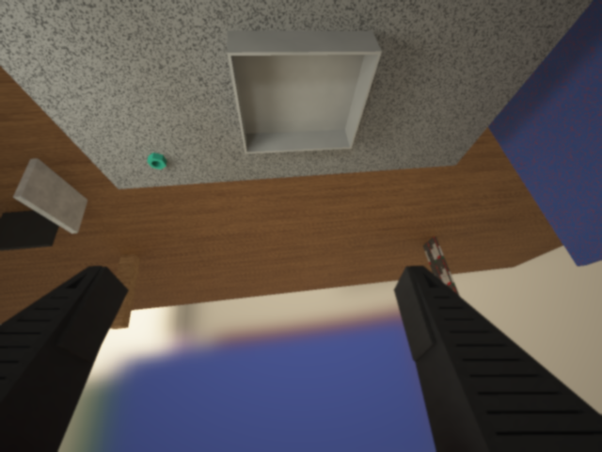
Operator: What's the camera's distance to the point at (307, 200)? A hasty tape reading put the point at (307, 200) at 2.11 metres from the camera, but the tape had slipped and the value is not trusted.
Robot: The depth is 2.12 metres.
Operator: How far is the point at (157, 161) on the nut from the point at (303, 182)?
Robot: The distance is about 1.48 metres.
